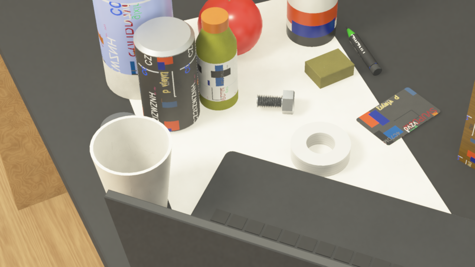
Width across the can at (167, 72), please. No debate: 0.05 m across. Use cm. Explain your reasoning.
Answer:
Physical size: about 5.0 cm (your figure)
Answer: 5.0 cm
